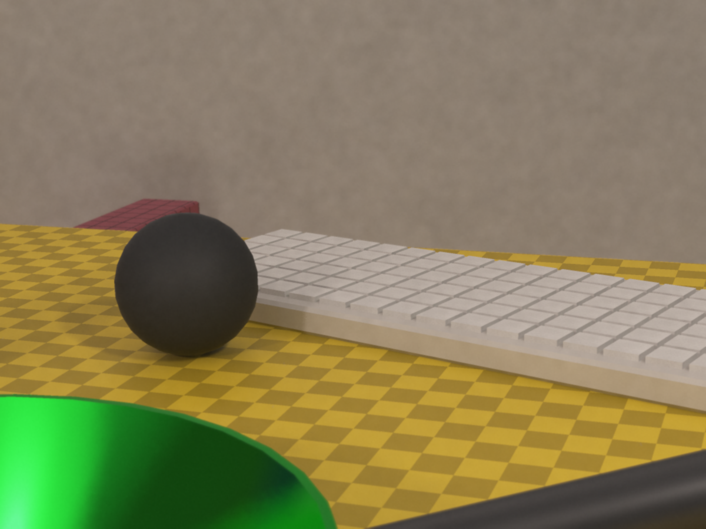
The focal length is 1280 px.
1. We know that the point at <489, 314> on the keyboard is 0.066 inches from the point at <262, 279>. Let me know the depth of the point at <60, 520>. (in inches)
16 inches
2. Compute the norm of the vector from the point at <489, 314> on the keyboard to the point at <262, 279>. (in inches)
It looks closer to 5.2 inches, so I'd double-check that 0.066 inches.
